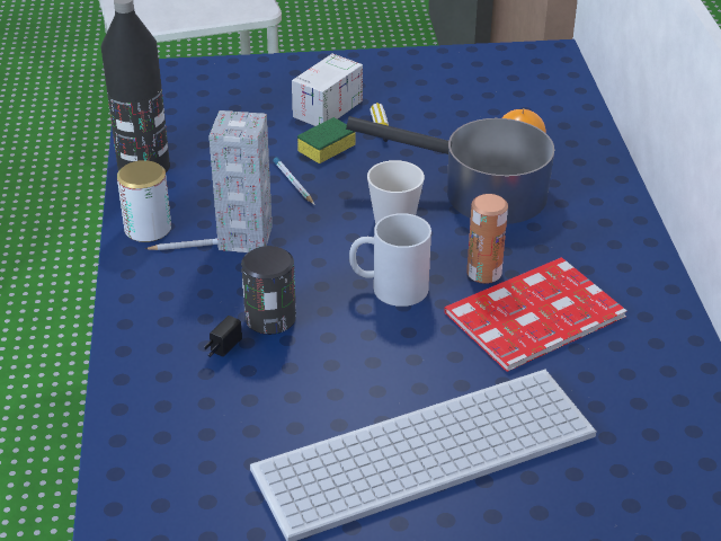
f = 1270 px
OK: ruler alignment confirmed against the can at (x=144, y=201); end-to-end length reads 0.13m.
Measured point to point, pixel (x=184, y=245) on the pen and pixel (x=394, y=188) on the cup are 0.36m apart.
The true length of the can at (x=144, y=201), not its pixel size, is 0.13m.
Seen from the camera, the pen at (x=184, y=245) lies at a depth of 2.04m.
